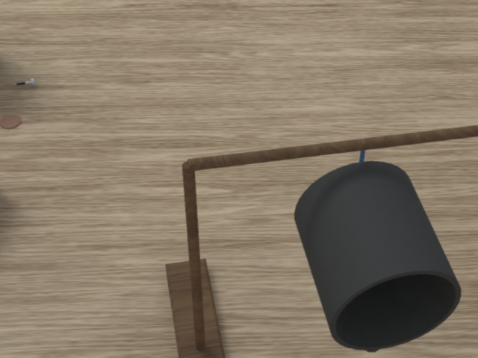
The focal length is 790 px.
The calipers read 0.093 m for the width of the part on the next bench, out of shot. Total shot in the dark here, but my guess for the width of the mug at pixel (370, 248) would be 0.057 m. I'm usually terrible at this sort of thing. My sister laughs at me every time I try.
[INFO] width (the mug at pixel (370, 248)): 0.07 m
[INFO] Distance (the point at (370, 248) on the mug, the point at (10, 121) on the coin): 0.433 m
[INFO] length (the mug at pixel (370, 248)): 0.106 m
